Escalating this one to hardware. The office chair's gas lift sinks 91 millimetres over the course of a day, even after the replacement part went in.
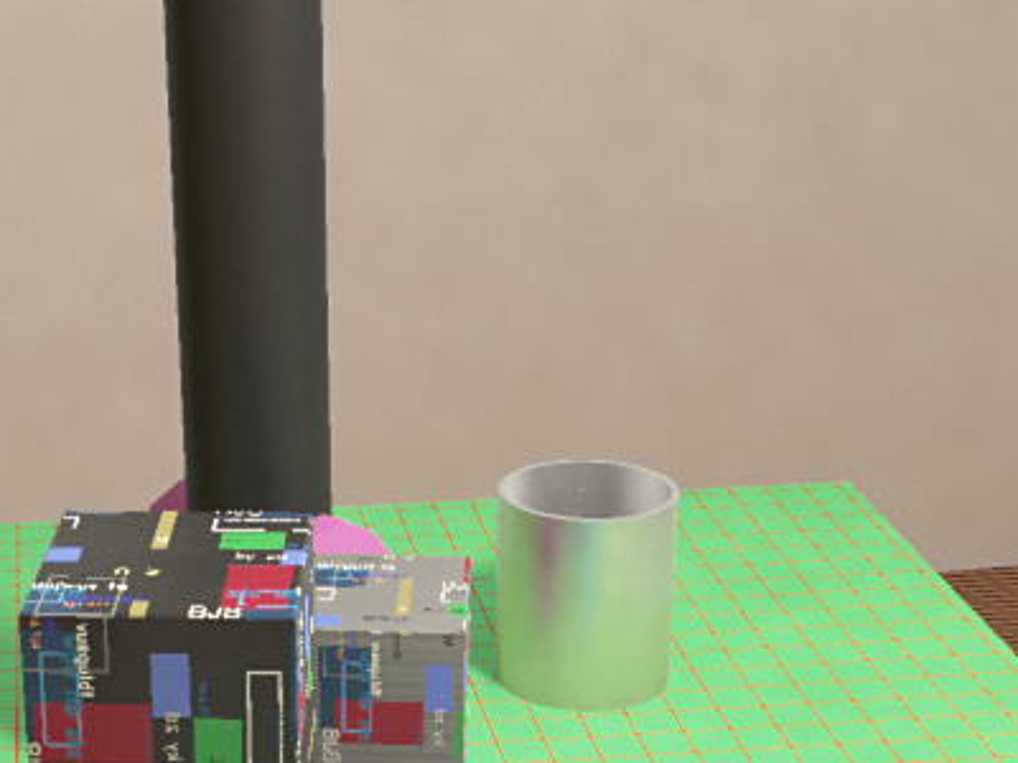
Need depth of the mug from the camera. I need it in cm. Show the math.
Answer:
Real size ≈ 7.7 cm
Edges: (497, 581), (673, 590)
Apparent size = sqrt((673 - 497)^2 + (590 - 581)^2) = 176 px
Focal length ≈ 2340 px
Depth = focal length * real size / apparent size = 2340 * 7.7 / 176 = 102.4 cm
